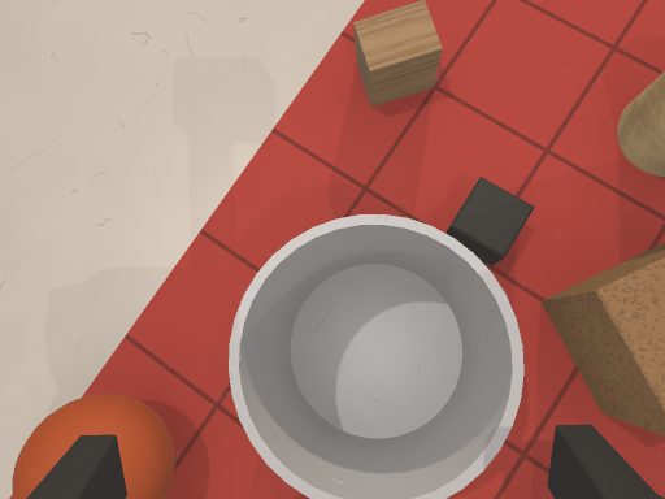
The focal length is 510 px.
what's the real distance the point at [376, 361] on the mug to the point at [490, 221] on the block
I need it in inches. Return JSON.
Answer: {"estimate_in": 3}
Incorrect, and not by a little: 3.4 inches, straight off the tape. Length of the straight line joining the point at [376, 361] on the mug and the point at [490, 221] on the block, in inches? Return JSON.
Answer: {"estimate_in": 3.4}
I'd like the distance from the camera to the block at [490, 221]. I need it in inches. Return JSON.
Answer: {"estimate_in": 9.1}
